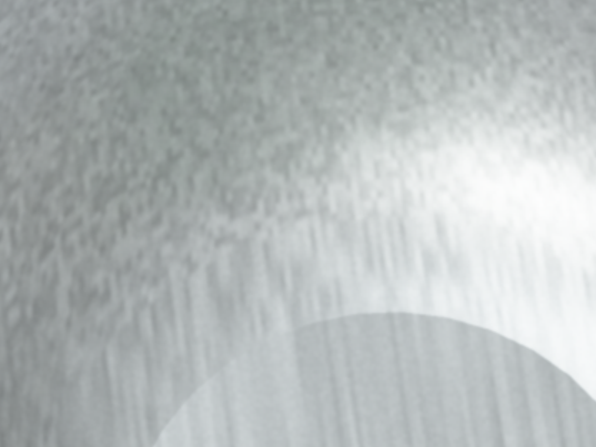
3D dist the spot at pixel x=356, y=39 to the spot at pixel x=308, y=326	3.6 centimeters
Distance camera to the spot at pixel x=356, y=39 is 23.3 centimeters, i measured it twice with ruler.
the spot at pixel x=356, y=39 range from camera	23.3 centimeters
